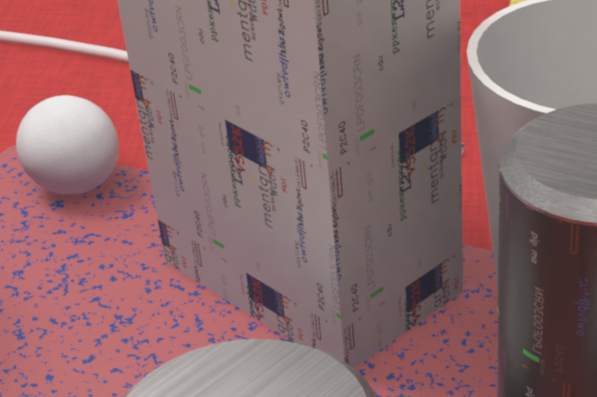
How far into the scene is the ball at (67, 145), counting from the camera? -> The z-distance from the camera to the ball at (67, 145) is 21.3 inches.
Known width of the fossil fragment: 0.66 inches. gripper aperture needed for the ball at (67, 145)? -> The true width of the ball at (67, 145) is 1.5 inches.
